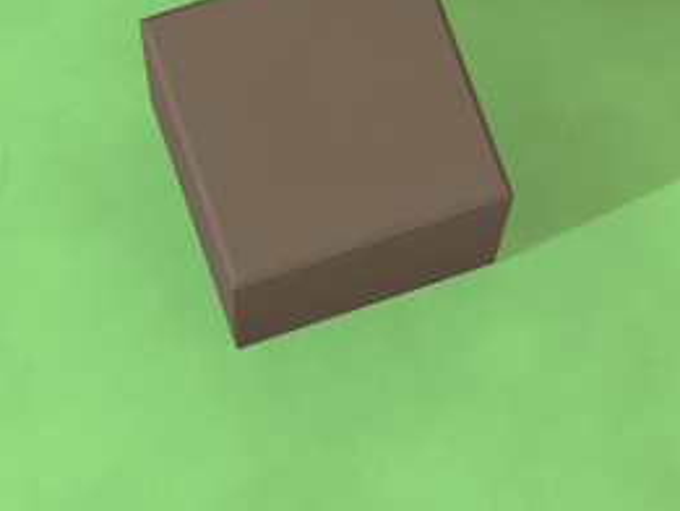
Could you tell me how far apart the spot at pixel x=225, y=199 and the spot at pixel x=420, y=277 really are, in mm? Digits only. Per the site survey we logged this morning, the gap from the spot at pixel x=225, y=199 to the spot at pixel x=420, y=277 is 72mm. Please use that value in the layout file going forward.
72
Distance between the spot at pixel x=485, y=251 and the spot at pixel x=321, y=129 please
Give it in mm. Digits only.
66
